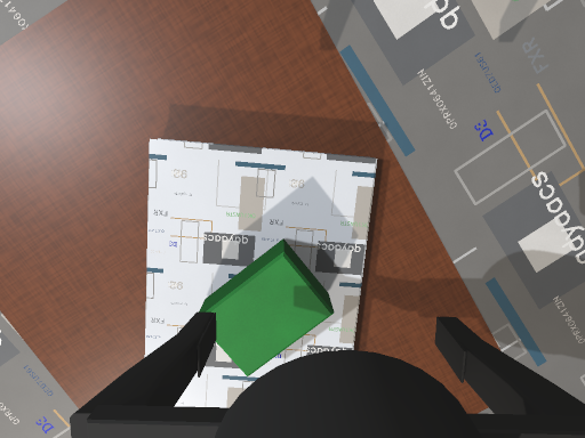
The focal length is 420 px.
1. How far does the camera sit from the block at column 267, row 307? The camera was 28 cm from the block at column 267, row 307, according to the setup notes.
28 cm
